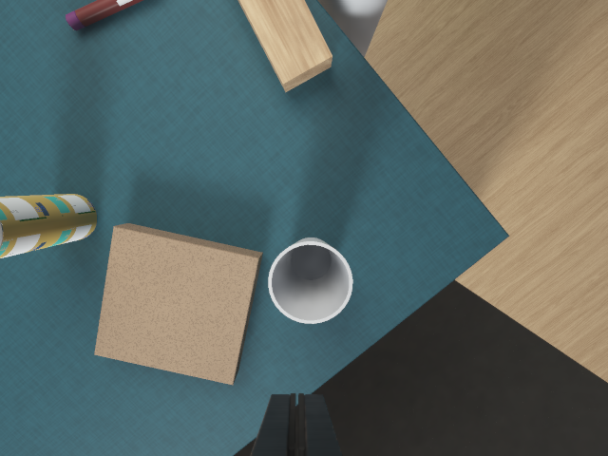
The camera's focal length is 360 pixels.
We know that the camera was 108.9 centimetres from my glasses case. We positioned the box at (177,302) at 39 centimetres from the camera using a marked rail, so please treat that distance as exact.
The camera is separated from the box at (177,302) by 39 centimetres.
